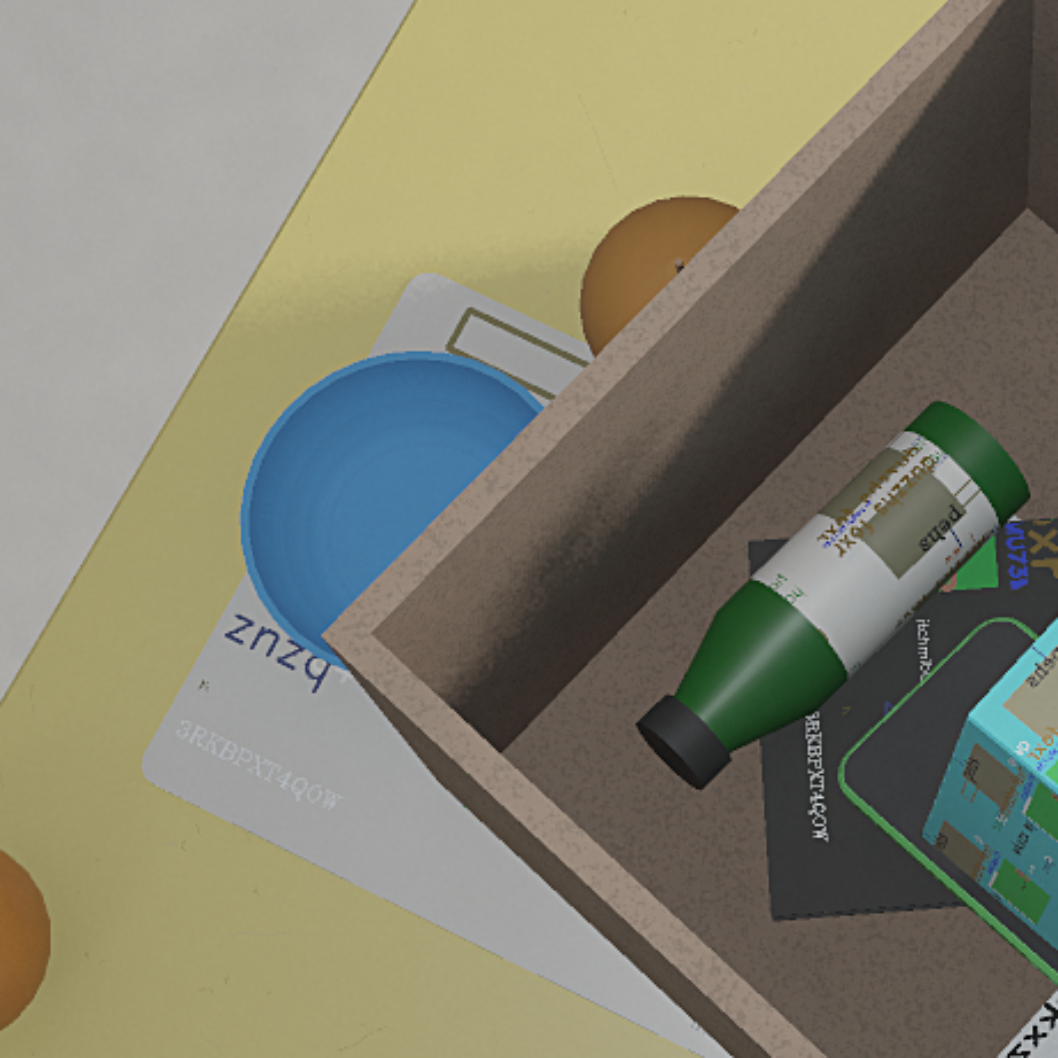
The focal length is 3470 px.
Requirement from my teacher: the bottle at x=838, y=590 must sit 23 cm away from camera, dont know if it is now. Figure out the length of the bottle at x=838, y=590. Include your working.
Distance ≈ 110.5 cm
Edge pixels: (663, 760), (994, 439)
Span in the image = sqrt((994 - 663)^2 + (760 - 439)^2) = 461 px
Physical span = distance * span in the image / focal length = 110.5 * 461 / 3470 = 14.7 cm
